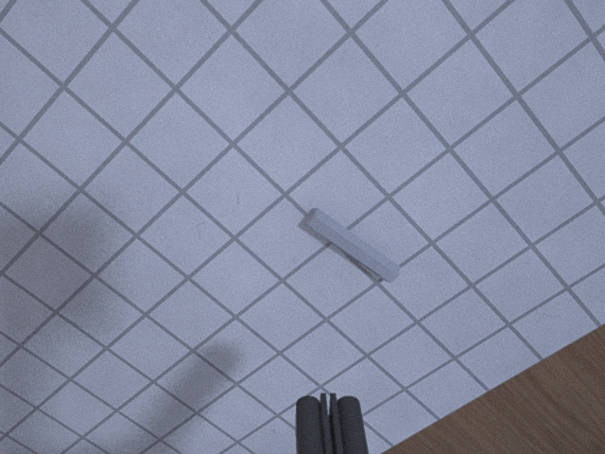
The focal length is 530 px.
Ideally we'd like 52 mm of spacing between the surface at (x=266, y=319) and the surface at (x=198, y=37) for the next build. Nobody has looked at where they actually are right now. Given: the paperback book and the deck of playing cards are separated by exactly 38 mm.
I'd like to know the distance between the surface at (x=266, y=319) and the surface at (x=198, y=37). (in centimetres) 9.4 cm
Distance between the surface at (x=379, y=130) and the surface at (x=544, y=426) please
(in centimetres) 115.7 cm
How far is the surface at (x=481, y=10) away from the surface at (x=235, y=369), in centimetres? 13.9 cm
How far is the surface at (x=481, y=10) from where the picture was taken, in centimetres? 13.9 cm
